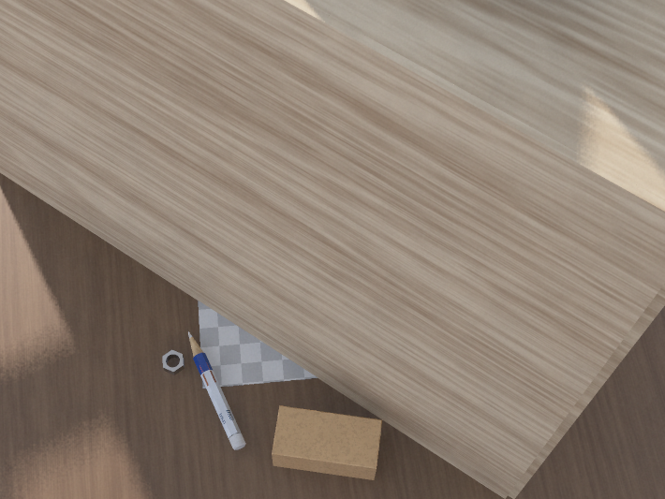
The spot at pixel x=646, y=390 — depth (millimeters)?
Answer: 872
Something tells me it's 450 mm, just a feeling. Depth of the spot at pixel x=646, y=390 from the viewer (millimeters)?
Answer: 872
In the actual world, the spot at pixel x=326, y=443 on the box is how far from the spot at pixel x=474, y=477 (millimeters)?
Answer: 119
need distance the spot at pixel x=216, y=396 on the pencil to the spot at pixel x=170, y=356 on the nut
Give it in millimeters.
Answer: 52
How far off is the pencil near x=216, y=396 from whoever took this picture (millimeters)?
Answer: 852
